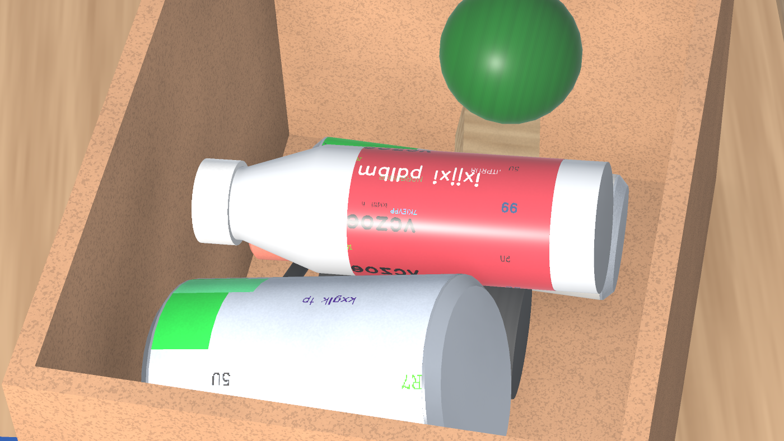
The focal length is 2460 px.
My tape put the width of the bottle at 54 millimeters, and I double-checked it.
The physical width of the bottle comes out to 54 millimeters.
